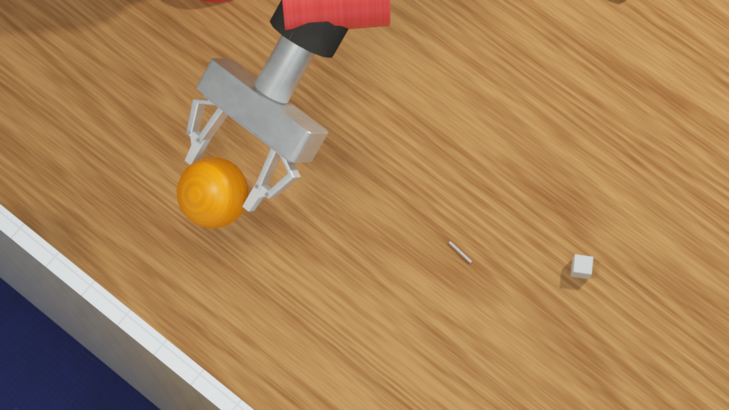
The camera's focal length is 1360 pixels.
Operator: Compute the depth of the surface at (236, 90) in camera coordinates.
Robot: about 4.8 ft
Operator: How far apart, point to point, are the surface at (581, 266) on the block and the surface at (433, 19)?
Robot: about 1.3 ft
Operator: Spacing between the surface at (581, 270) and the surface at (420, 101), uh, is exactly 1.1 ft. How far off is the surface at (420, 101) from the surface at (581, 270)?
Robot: 1.1 ft
